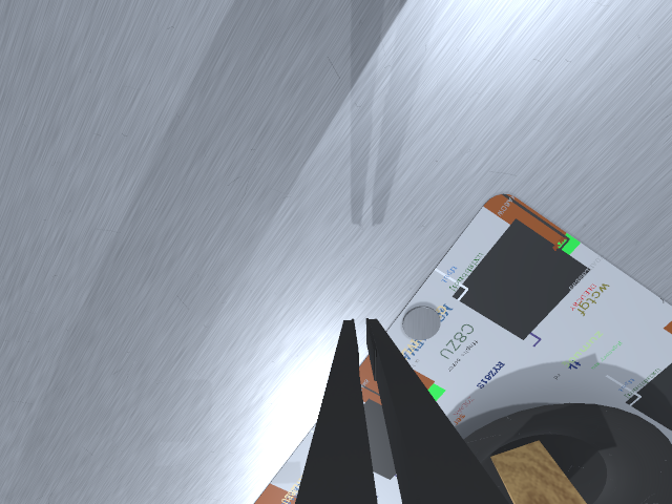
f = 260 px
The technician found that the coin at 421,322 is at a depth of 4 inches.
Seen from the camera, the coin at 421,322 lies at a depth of 4 inches.
